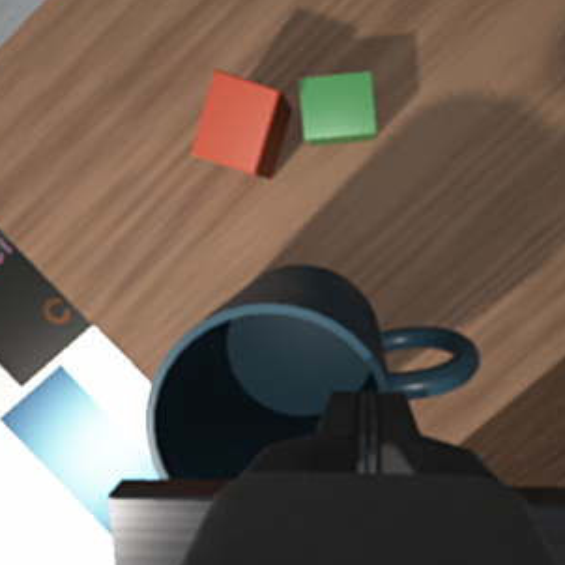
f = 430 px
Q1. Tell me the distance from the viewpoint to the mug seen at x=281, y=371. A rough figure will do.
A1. 23 centimeters

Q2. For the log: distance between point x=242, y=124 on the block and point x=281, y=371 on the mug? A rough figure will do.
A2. 12 centimeters

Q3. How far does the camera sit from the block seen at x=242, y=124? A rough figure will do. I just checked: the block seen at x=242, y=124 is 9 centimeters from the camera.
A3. 9 centimeters

